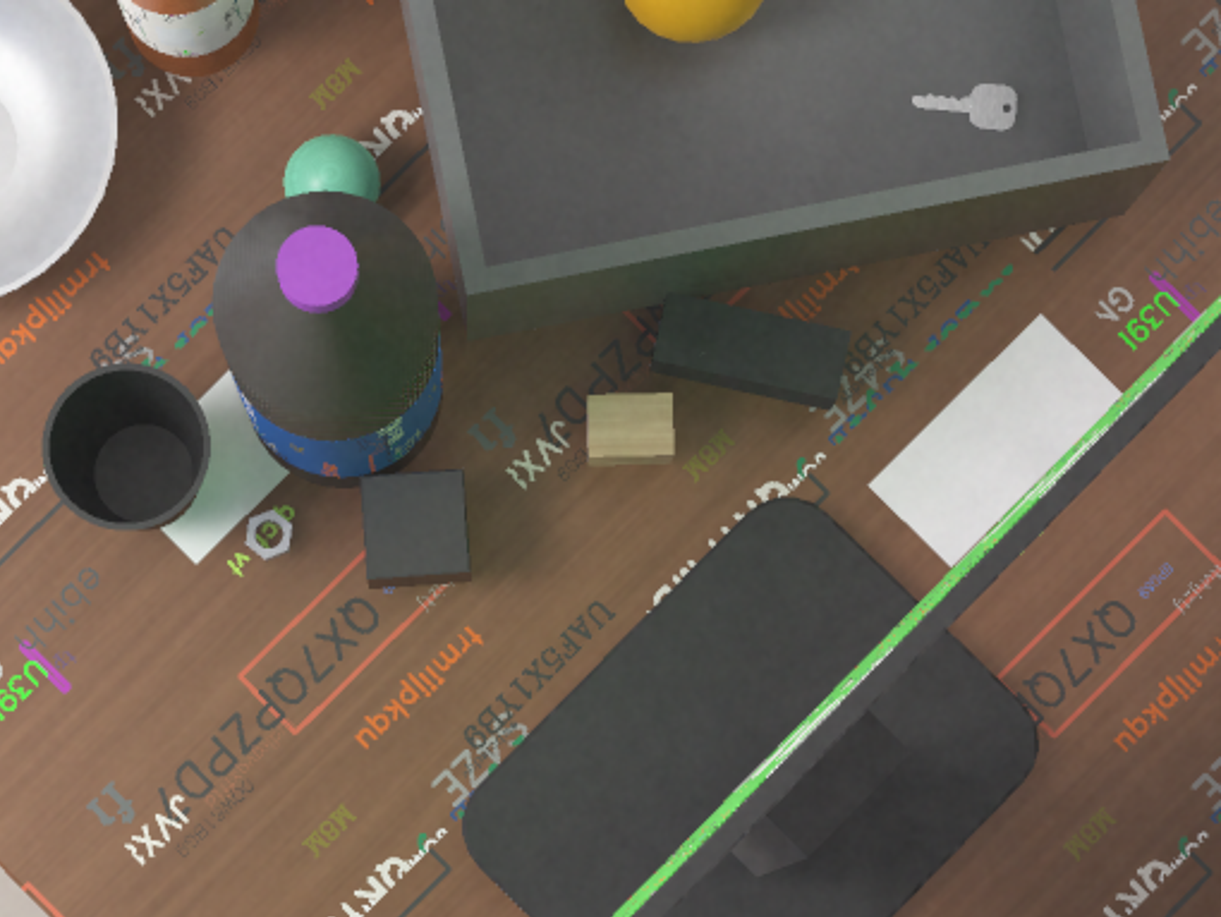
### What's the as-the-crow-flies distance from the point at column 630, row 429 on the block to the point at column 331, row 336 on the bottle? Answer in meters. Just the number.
0.28

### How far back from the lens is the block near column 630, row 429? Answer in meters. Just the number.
1.74

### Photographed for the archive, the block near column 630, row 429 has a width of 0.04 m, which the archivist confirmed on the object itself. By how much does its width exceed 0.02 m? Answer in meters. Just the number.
0.02

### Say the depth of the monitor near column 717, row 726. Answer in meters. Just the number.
1.9

